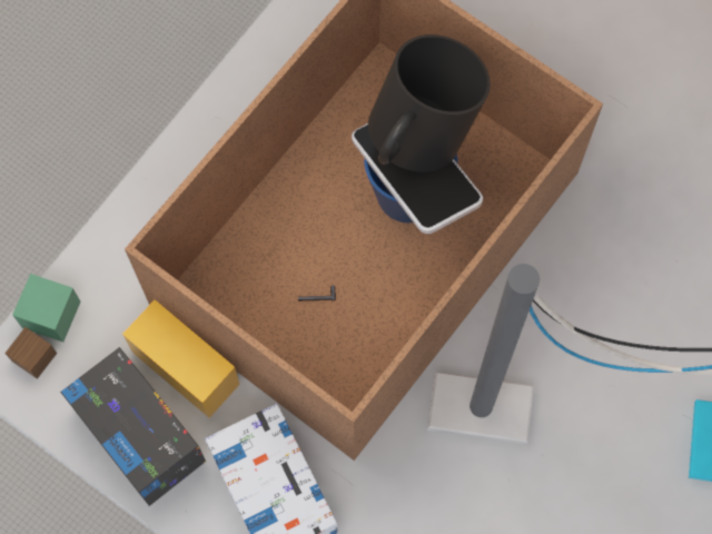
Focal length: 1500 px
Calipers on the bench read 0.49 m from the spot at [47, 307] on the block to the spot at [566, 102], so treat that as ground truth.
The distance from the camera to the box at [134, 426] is 1.26 m.
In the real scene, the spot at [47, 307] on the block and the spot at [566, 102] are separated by 0.49 m, point to point.
